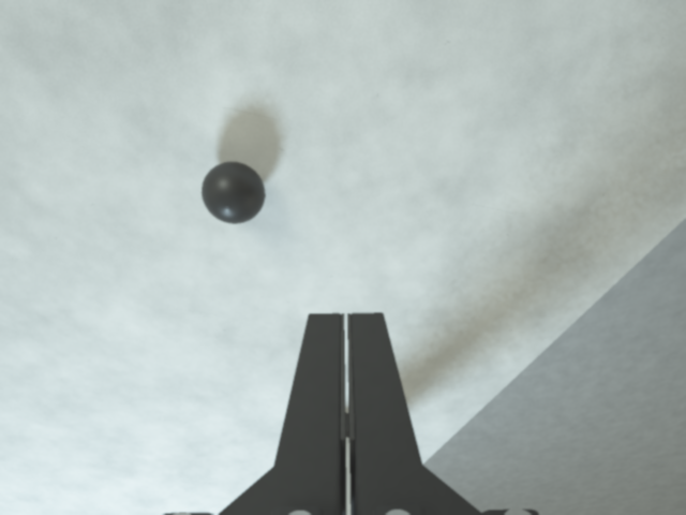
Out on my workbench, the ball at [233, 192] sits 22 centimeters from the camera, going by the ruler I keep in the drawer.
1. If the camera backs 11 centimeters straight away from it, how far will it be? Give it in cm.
That would be 33 centimeters.
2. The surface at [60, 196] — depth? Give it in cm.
25.9 centimeters.
